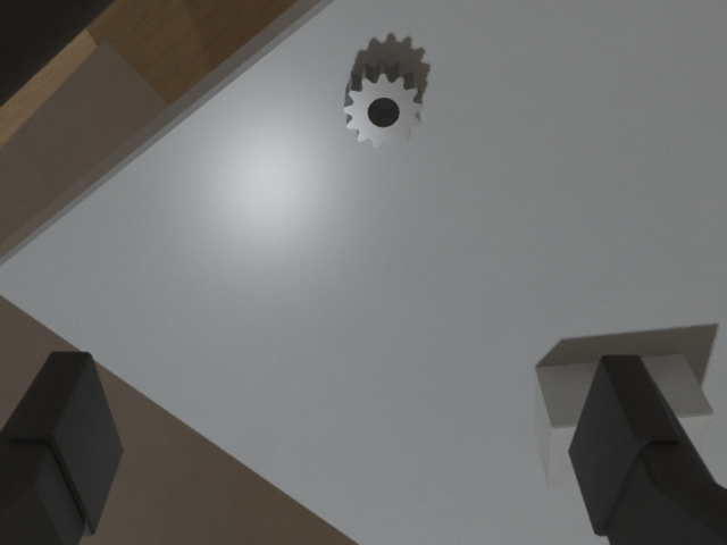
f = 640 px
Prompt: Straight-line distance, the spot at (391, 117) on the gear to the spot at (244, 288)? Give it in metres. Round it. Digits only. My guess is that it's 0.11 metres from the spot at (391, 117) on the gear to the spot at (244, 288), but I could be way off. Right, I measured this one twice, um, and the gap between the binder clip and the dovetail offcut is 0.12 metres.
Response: 0.1

